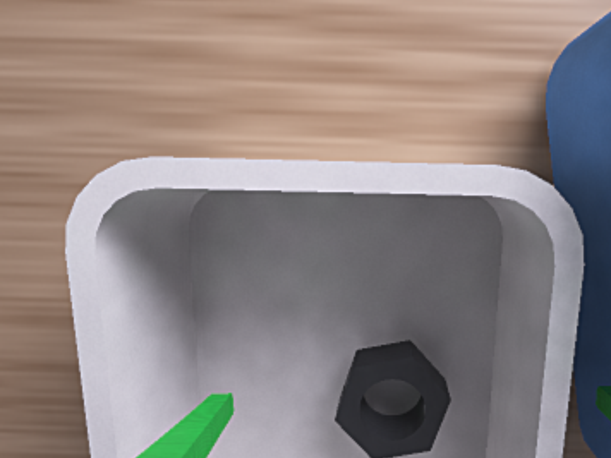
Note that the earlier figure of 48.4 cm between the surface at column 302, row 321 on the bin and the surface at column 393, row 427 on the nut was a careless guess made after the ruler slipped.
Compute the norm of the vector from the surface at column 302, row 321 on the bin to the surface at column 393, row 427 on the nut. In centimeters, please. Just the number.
5.6
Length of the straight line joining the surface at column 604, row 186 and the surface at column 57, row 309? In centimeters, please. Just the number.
20.9
